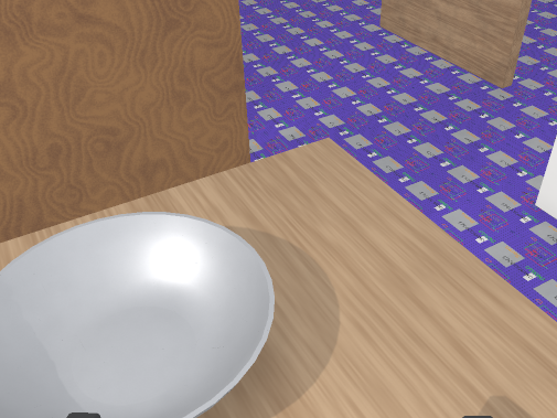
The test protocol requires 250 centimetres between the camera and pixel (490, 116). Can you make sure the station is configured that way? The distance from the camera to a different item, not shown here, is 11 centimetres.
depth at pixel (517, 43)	234 centimetres
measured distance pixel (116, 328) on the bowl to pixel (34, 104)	36 centimetres
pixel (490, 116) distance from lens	227 centimetres
